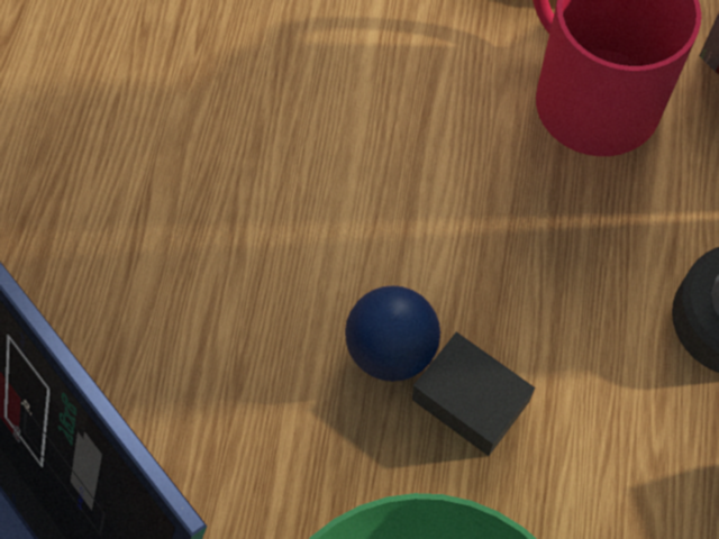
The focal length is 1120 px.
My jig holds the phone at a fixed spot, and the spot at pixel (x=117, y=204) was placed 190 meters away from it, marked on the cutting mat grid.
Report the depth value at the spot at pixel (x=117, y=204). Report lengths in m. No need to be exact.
Roughly 0.74 meters. The 190 meters figure must have the wrong number or unit.
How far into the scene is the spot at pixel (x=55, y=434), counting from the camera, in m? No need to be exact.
About 0.53 meters
